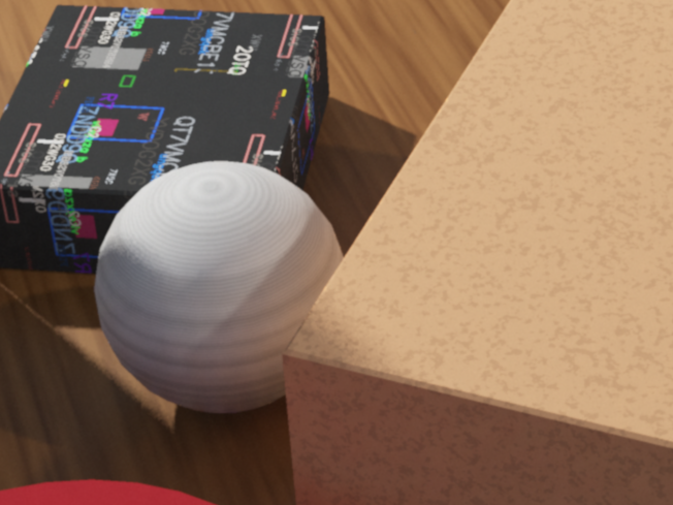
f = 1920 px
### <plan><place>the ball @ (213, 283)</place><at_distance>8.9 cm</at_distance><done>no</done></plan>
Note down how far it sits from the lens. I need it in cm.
40.6 cm

